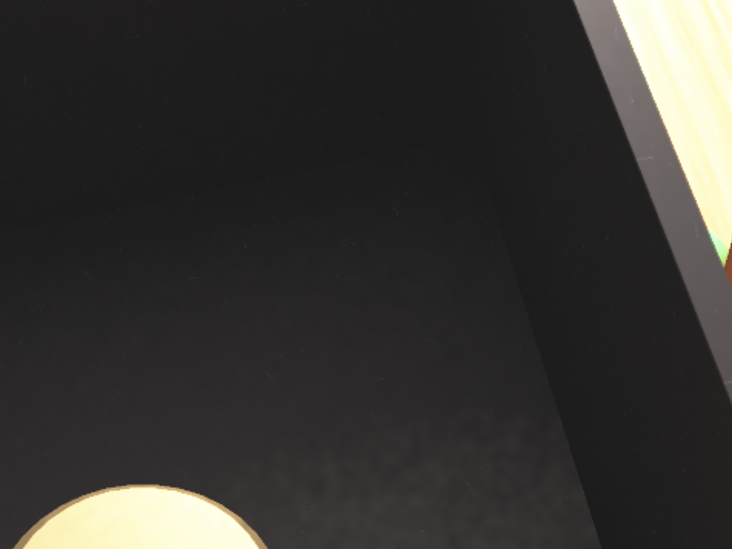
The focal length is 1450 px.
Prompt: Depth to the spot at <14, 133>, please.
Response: 0.588 m

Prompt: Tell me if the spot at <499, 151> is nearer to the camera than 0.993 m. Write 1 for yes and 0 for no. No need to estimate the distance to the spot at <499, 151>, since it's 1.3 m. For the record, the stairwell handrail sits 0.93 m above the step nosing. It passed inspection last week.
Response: 0

